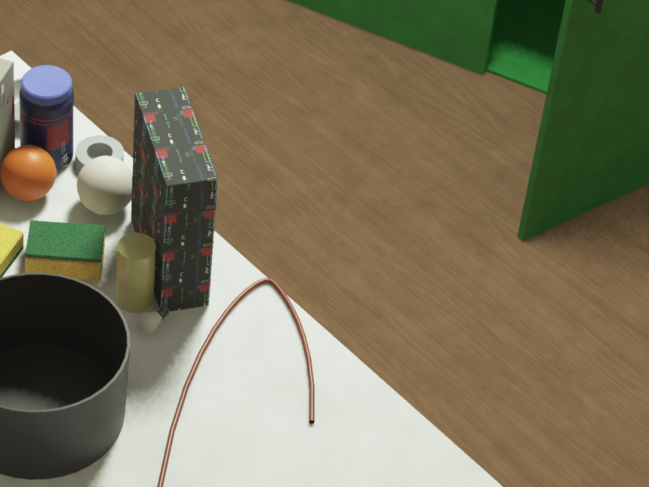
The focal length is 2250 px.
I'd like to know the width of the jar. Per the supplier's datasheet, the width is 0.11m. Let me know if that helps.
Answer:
0.11m
